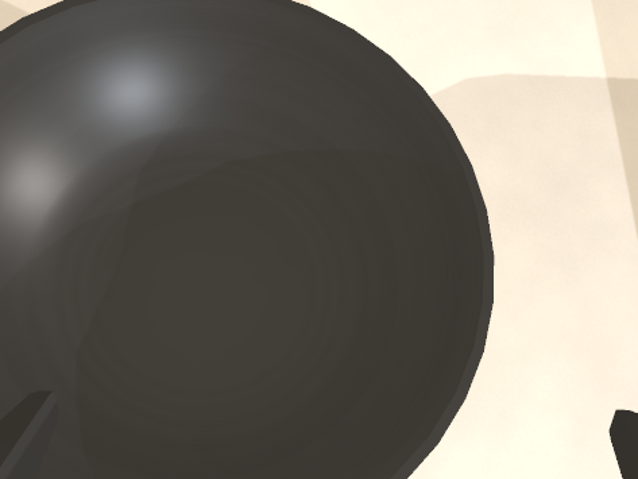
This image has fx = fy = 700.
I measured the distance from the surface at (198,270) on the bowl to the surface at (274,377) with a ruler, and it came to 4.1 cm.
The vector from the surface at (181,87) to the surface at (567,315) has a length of 15 cm.
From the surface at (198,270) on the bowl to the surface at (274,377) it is 4.1 cm.
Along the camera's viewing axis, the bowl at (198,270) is 22.3 cm out.
